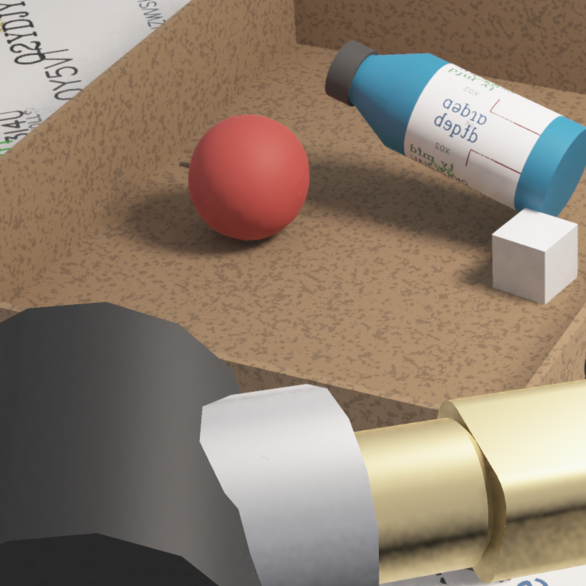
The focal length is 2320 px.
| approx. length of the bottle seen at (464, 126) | 0.134 m. |
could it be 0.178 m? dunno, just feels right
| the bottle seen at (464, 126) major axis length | 0.134 m. |
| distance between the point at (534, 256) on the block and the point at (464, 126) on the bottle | 0.075 m. |
